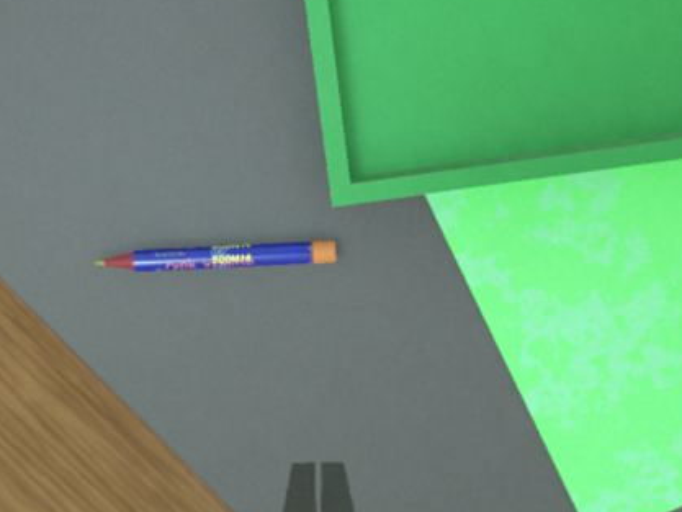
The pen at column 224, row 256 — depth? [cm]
31.8 cm
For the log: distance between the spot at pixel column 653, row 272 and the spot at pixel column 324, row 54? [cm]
16 cm
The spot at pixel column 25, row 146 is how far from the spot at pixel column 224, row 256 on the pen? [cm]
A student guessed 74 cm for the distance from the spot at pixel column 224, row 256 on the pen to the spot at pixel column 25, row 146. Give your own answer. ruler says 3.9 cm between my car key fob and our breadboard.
8.7 cm
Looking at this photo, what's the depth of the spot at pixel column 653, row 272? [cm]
33.5 cm
